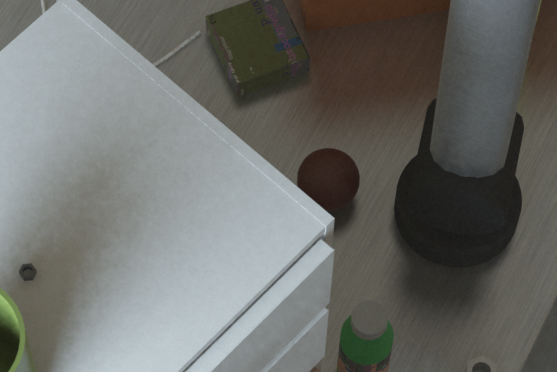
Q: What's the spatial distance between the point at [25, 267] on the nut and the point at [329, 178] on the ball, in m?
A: 0.58
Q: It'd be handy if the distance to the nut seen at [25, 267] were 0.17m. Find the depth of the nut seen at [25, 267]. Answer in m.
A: 1.31
